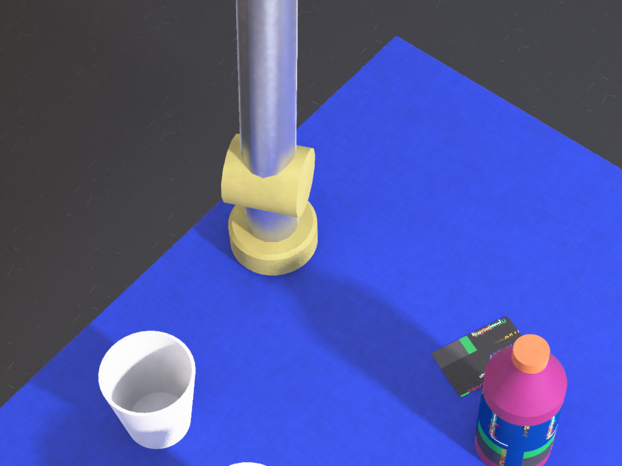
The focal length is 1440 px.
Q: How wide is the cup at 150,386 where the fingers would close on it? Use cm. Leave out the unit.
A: 8.3
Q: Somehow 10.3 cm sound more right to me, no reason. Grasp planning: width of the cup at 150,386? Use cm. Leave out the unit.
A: 8.3
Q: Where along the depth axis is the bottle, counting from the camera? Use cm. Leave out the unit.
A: 118.9
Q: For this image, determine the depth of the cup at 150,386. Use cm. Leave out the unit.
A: 133.4
